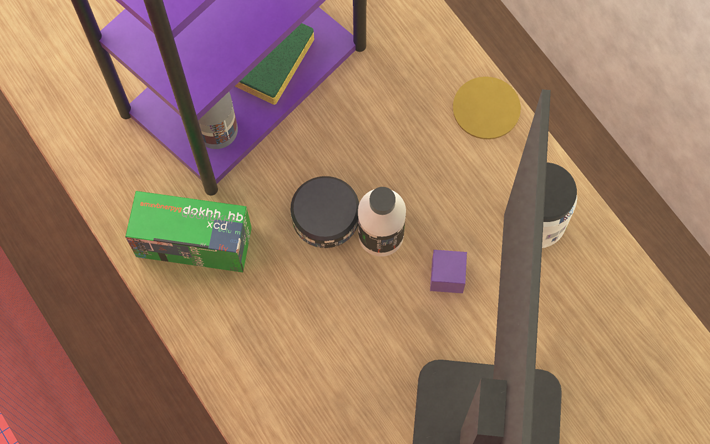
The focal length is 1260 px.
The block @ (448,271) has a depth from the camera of 1.5 m.
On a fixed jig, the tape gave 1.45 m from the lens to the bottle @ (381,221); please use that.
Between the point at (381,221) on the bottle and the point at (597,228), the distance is 0.29 m.
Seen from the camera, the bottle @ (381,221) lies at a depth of 1.45 m.
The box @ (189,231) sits 1.47 m from the camera.
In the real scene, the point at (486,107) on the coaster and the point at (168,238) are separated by 0.44 m, point to point.
